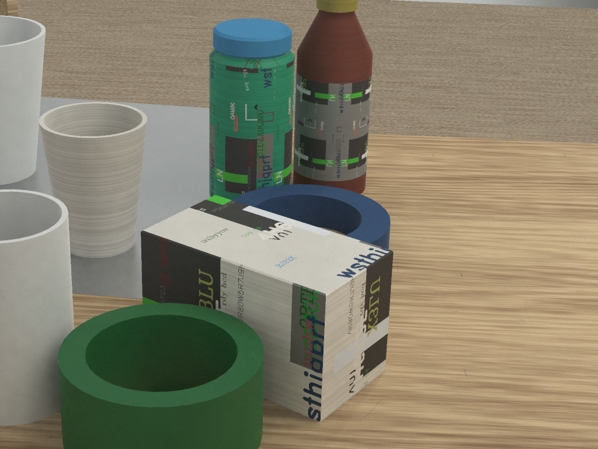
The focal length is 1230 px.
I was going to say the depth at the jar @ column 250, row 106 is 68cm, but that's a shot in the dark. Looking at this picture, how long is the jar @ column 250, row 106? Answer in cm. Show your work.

Depth ≈ 87.2 cm
Endpoints: (252, 18), (252, 190)
Apparent size = 190 − 18 = 172 px
Real size = depth × apparent size / focal length = 87.2 × 172 / 1230 = 12.2 cm
